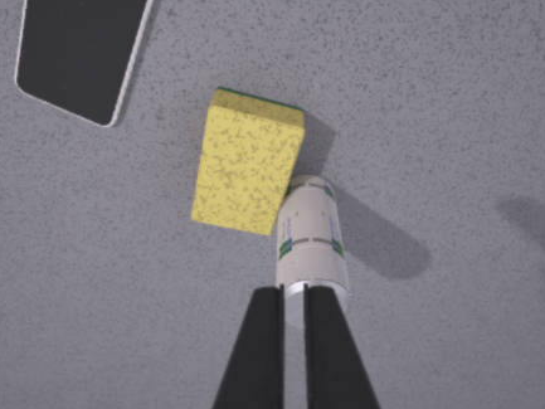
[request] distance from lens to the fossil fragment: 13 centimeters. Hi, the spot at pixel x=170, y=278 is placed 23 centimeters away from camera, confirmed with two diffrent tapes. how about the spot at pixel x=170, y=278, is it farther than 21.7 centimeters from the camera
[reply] Yes.
